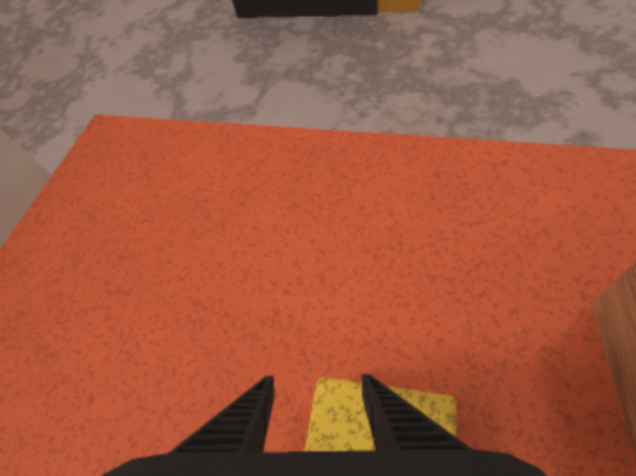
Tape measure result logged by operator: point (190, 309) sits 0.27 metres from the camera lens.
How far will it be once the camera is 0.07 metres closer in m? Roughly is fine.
0.2 metres

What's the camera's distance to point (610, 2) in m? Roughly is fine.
1.37 metres

